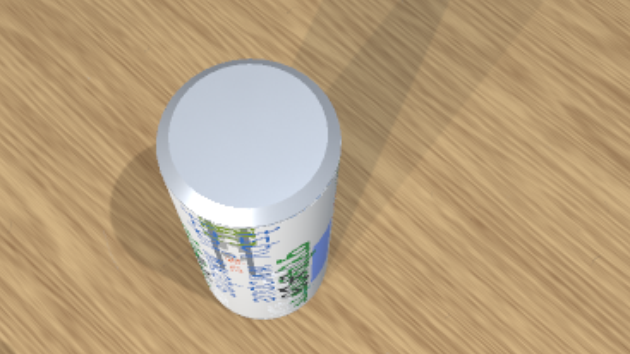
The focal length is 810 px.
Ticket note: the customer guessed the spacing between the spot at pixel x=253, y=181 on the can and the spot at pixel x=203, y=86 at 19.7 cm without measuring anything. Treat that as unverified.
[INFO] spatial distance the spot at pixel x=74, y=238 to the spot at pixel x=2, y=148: 5.5 cm
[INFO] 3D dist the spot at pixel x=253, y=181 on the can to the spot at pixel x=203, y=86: 3.3 cm
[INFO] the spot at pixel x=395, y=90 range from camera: 38.6 cm
